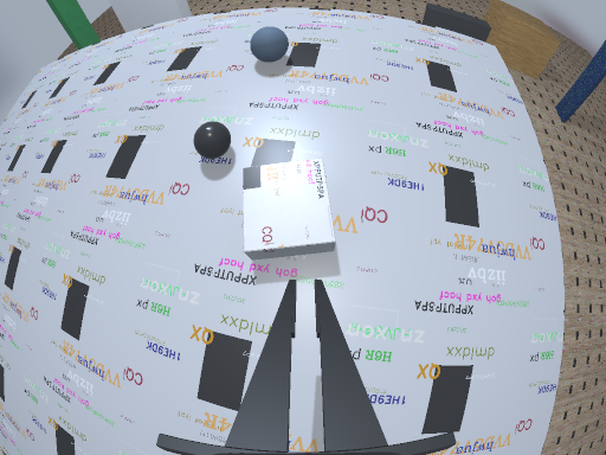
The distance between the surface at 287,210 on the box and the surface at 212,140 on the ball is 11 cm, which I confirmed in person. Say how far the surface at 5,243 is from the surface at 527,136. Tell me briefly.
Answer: 88.8 cm
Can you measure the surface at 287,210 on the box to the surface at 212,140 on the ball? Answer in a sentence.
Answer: The stated value is 11 cm.
